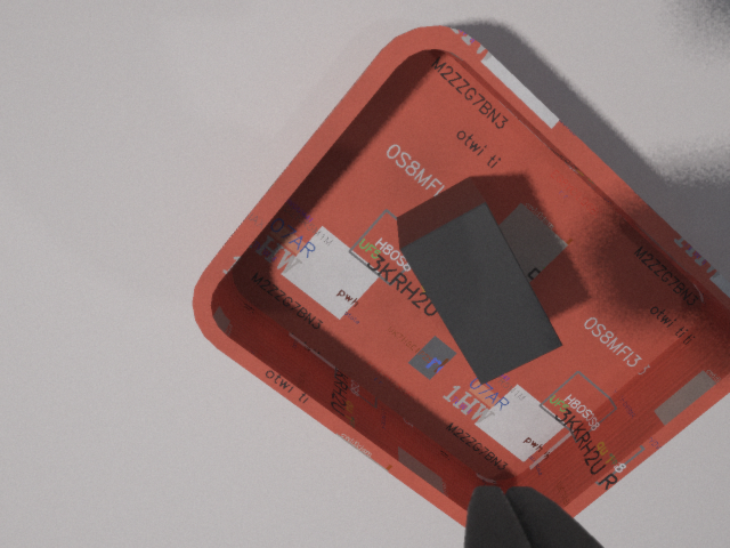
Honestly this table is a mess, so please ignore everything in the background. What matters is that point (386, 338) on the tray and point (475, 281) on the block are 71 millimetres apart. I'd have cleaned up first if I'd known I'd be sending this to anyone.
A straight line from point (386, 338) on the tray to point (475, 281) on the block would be 71 millimetres long.
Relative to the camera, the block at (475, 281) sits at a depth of 227 millimetres.
